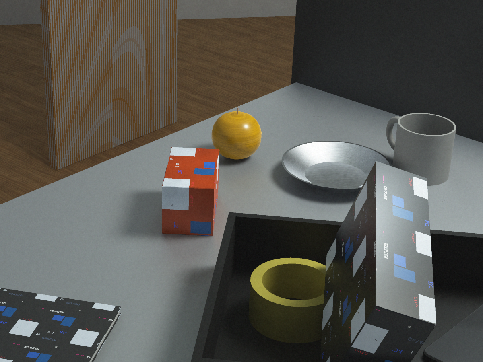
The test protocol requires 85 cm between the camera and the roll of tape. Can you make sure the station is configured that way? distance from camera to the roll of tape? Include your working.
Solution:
Real size ≈ 8.4 cm
Endpoints: (249, 297), (323, 302)
Apparent size = √((323 - 249)² + (302 - 297)²) = 74 px
Focal length ≈ 960 px
Distance from the camera = focal length × real size / apparent size = 960 × 8.4 / 74 = 109.0 cm
